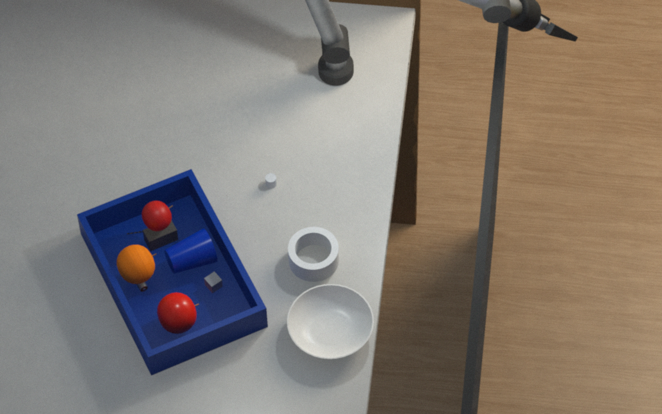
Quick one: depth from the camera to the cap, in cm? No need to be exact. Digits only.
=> 507
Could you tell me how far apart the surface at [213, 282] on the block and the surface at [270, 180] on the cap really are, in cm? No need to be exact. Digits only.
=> 28
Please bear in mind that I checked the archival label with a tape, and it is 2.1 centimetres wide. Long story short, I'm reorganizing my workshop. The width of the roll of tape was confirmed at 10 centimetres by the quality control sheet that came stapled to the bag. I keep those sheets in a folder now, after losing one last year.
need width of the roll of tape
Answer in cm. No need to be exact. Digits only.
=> 10
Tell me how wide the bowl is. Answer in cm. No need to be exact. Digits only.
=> 17
